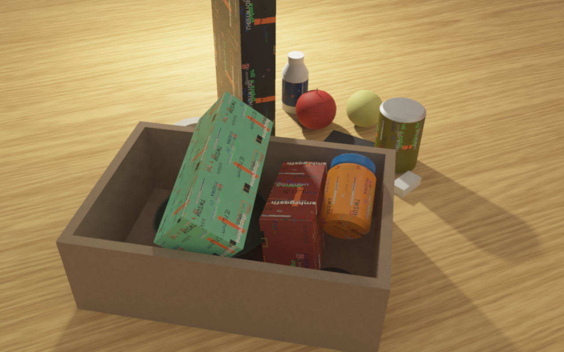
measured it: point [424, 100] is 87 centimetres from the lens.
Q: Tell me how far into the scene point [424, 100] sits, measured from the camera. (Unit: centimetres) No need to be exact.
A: The camera is separated from point [424, 100] by 87 centimetres.
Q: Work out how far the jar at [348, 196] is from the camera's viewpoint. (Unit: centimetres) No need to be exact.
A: The jar at [348, 196] is at a depth of 54 centimetres.
